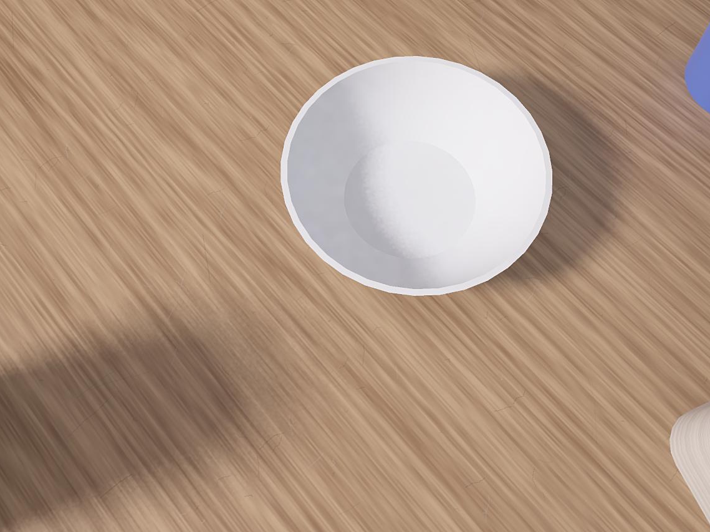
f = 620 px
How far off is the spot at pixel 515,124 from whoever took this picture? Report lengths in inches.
12 inches
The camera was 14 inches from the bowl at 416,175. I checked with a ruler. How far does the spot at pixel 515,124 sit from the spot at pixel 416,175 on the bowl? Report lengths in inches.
2.4 inches
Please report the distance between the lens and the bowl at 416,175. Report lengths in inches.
14 inches
